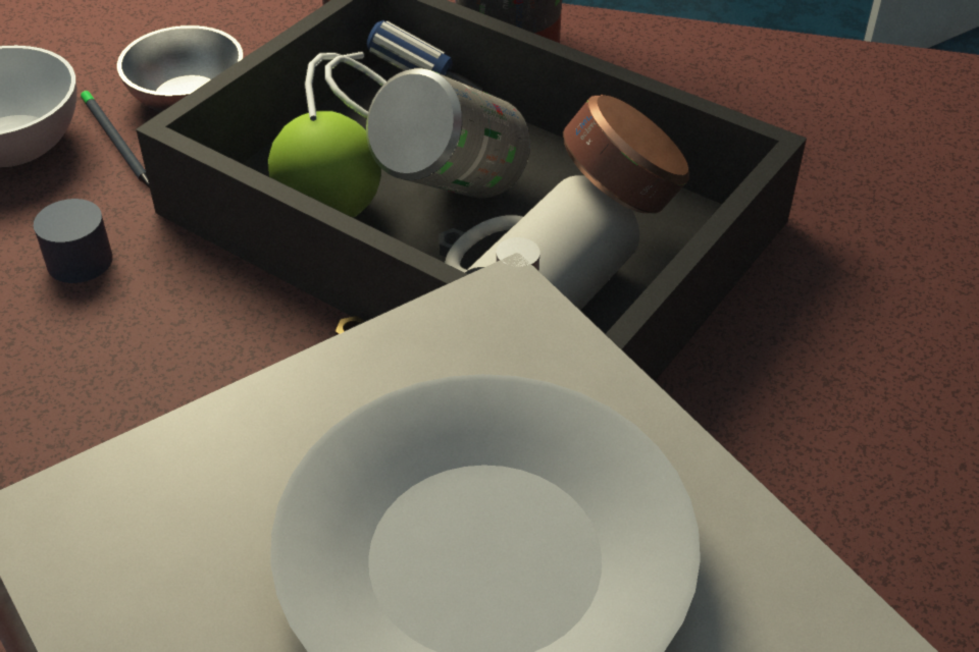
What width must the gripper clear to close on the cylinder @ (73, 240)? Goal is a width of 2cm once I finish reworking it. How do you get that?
Depth: about 86.2 cm
Endpoints: (41, 249), (105, 232)
Apparent span = sqrt((105 - 41)^2 + (249 - 232)^2) = 66 px
Focal length: about 1280 px
Real span = depth * apparent span / focal length = 86.2 * 66 / 1280 = 4.4 cm
